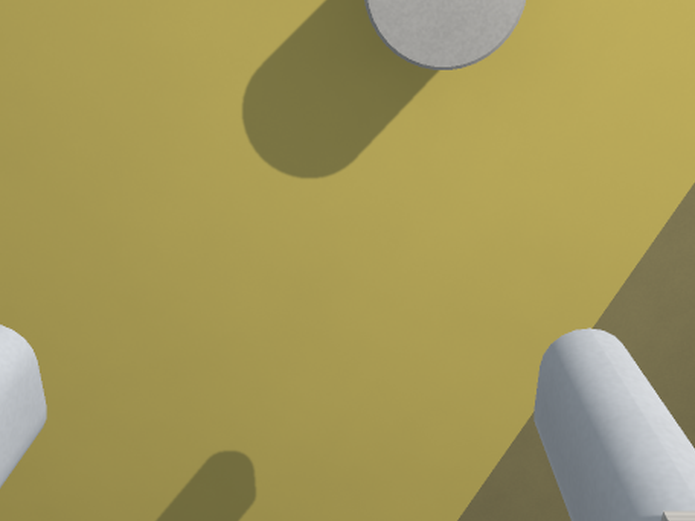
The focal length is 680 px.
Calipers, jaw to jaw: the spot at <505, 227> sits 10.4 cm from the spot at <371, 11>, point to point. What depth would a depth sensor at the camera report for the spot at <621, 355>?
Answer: 10.9 cm
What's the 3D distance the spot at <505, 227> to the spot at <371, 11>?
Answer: 10.4 cm
